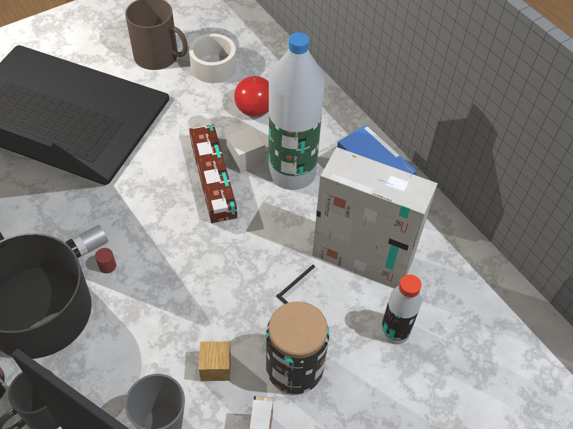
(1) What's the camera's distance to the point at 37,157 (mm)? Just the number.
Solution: 1270
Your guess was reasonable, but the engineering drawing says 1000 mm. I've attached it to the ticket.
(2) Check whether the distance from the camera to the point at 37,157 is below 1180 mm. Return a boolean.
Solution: true
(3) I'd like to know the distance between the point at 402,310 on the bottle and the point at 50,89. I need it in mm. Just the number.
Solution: 648
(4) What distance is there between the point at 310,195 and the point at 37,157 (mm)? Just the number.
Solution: 386
